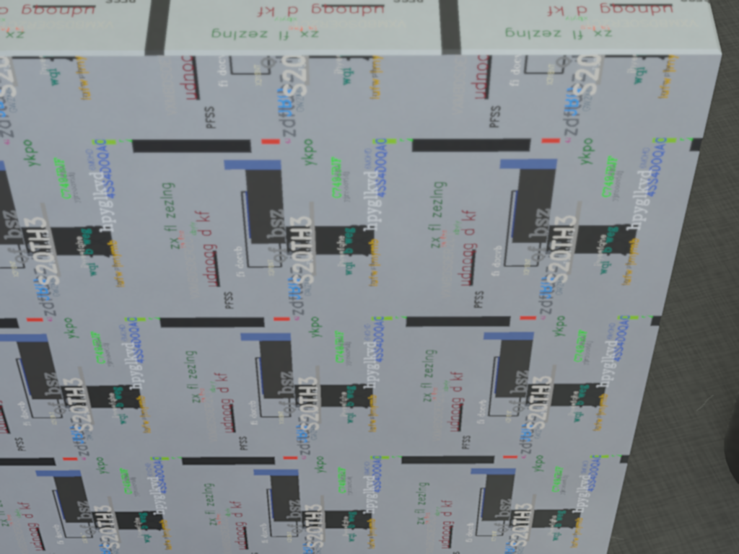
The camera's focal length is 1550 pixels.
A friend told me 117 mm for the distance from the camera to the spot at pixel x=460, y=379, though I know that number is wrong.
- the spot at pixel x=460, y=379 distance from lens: 410 mm
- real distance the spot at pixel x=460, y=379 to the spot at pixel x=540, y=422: 30 mm
